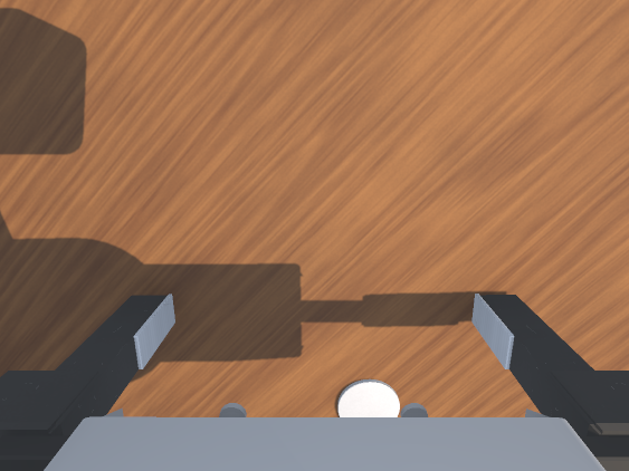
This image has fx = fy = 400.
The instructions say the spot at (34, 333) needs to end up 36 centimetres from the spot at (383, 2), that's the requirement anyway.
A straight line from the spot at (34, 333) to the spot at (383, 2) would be 16.6 centimetres long.
